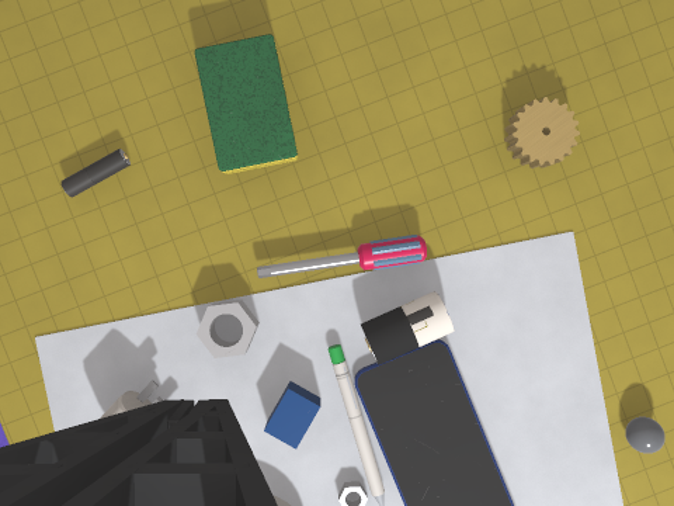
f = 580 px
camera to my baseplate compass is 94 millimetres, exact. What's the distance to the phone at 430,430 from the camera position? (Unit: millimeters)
Approximately 444 millimetres.
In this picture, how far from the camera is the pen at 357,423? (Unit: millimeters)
Roughly 440 millimetres.
